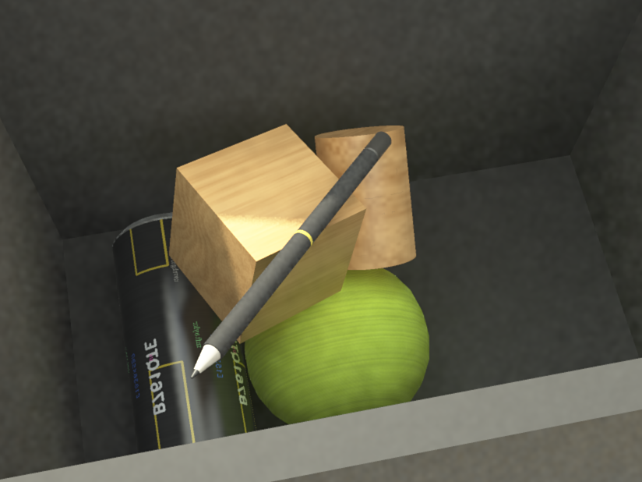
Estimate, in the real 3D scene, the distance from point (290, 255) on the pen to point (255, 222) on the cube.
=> about 0.027m
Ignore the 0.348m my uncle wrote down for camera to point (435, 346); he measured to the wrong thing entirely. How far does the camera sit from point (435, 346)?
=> about 0.492m
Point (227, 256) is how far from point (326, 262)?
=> about 0.042m
